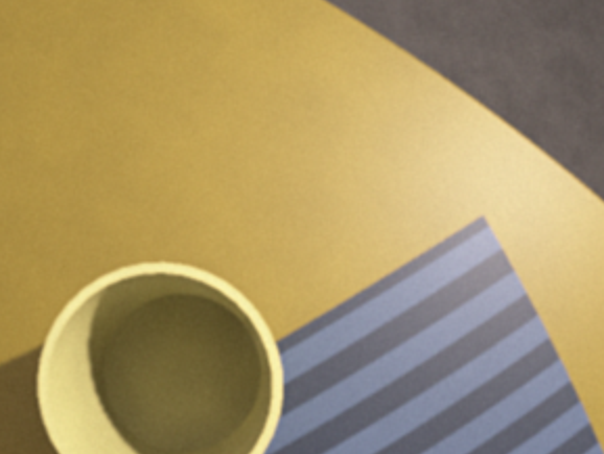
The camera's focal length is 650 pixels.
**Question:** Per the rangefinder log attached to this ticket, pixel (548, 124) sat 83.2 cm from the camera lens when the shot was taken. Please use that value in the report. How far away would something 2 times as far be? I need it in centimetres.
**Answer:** 166.4 cm

